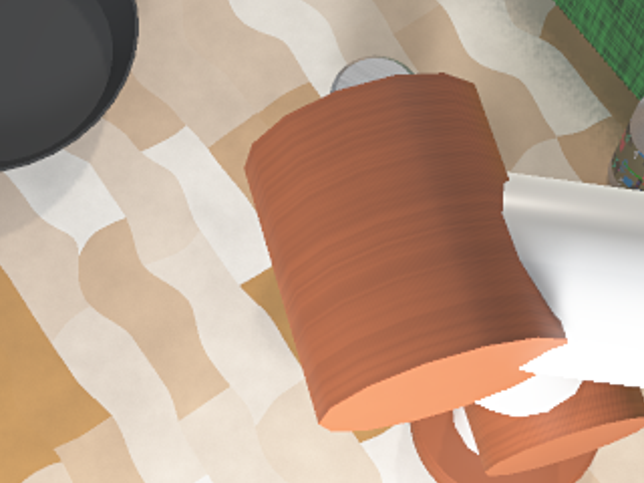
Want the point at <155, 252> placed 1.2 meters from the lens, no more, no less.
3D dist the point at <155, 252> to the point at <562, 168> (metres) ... 0.327
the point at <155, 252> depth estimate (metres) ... 1.043
